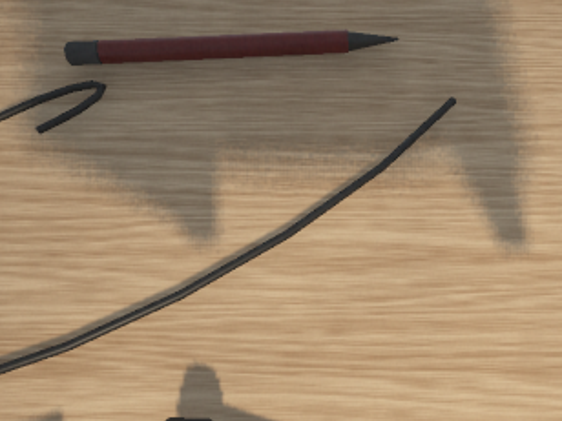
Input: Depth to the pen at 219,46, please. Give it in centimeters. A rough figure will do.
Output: 29
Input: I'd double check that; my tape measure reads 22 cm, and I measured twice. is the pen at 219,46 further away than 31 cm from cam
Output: nope
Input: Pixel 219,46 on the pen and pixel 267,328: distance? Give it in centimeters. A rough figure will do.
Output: 10
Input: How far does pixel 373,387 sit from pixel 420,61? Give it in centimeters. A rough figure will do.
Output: 12
